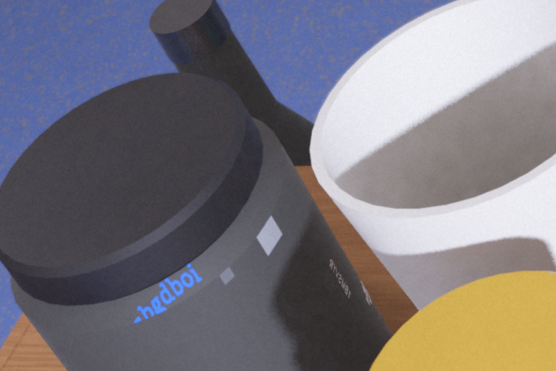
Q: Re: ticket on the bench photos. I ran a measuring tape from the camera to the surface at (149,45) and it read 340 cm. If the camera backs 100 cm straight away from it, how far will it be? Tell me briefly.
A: It works out to 440 cm.
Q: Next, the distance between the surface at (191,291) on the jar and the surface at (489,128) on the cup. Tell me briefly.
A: Straight line: 11.1 cm.
